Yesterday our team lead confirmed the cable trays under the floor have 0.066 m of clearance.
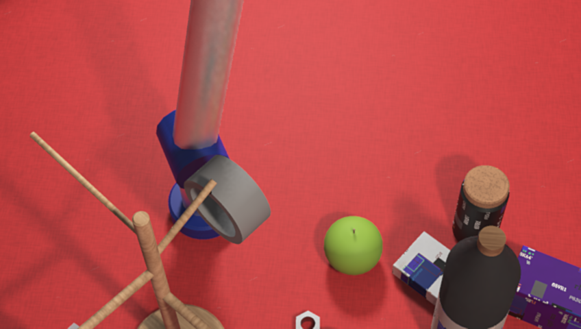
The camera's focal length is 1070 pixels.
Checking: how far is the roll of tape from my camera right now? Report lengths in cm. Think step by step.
Actual span ≈ 9.6 cm
Opposite edges: (200, 168), (255, 229)
Span in pixels = √((255 − 200)² + (229 − 168)²) = 82 px
Distance from the camera = focal length × actual span / span in pixels = 1070 × 9.6 / 82 = 125.3 cm
